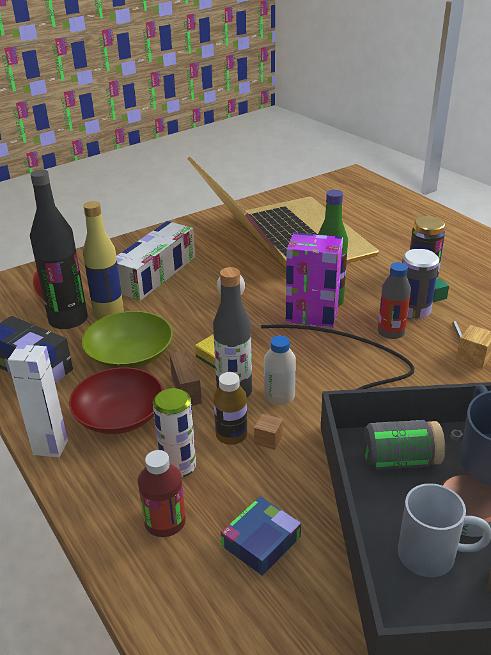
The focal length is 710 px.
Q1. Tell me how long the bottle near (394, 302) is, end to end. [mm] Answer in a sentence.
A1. Along its longest axis, the bottle near (394, 302) measures 146 millimeters.

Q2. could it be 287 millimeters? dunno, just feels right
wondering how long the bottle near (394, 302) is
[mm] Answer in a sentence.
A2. The longest visible dimension of the bottle near (394, 302) is 146 millimeters.

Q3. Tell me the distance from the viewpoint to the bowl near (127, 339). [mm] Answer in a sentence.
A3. Seen from the camera, the bowl near (127, 339) lies at a depth of 1320 millimeters.

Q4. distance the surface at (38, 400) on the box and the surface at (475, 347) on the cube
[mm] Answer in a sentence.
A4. From the surface at (38, 400) on the box to the surface at (475, 347) on the cube it is 725 millimeters.

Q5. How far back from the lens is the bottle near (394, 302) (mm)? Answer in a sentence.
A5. The z-distance from the camera to the bottle near (394, 302) is 1267 millimeters.

